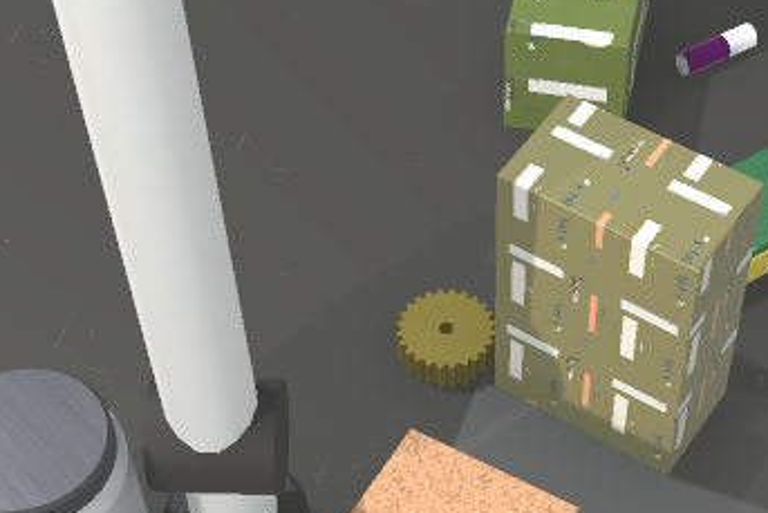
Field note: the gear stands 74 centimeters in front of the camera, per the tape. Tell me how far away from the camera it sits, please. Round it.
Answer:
No need to estimate: it's 74 centimeters.
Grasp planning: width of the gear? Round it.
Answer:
4 centimeters
